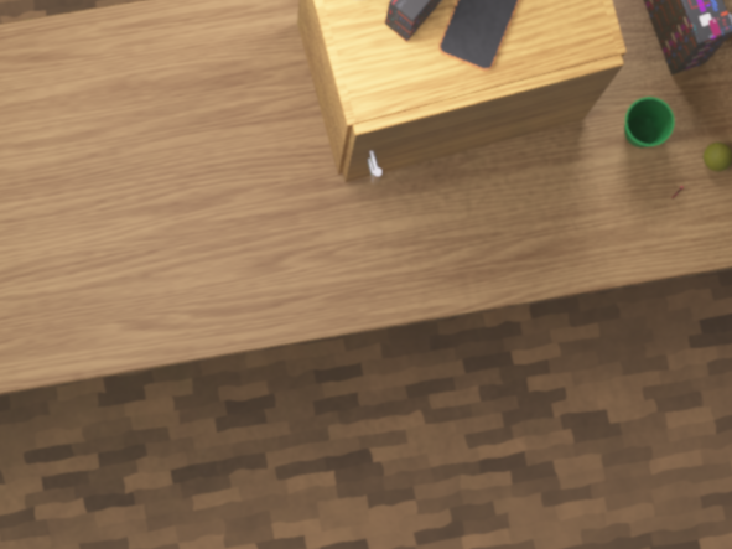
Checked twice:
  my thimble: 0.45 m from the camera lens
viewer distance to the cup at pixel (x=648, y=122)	4.94 m.
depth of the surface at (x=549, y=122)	4.84 m.
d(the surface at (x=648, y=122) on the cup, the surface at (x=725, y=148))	0.12 m.
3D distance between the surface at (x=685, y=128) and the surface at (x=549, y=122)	0.23 m.
